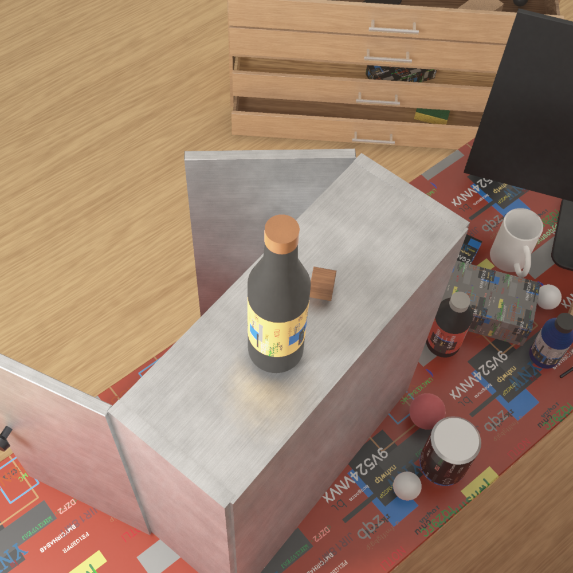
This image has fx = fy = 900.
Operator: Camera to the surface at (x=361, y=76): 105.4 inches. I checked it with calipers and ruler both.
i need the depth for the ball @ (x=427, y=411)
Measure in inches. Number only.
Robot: 54.7
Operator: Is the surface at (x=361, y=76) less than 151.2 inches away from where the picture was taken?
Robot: Yes
